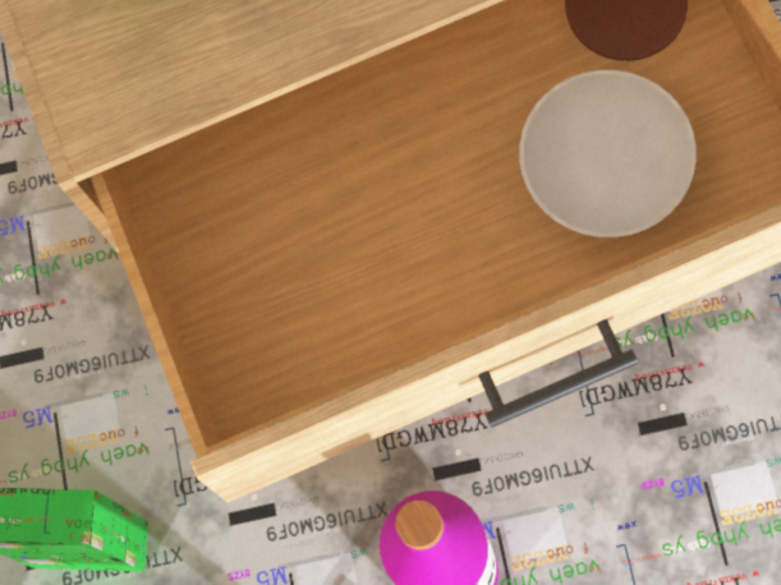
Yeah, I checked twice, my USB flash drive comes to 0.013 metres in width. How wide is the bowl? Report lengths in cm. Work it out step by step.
Distance from the camera ≈ 136.9 cm
Edge pixels: (529, 192), (684, 115)
Apparent size = √((684 - 529)² + (192 - 115)²) = 173 px
Focal length ≈ 1960 px
Actual size = distance from the camera × apparent size / focal length = 136.9 × 173 / 1960 = 12.1 cm
